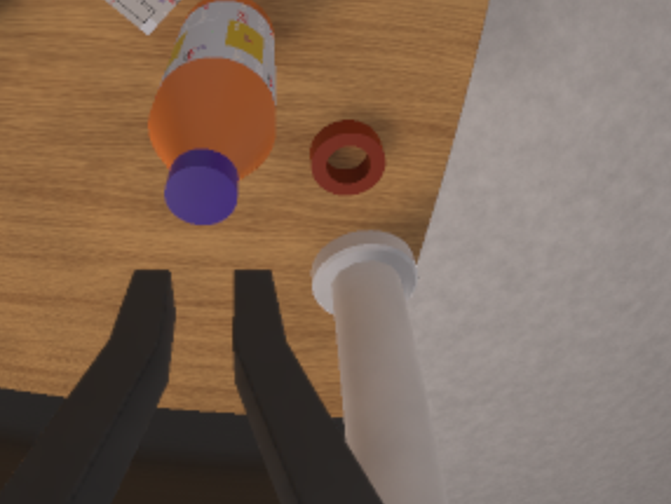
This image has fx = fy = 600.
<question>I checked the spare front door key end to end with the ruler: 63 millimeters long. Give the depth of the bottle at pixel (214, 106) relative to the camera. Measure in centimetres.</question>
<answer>25 centimetres</answer>
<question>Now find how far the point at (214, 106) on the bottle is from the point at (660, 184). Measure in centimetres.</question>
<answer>179.3 centimetres</answer>
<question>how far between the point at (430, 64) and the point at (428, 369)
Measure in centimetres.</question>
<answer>186.6 centimetres</answer>
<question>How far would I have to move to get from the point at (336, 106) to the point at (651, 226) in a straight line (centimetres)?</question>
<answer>173.5 centimetres</answer>
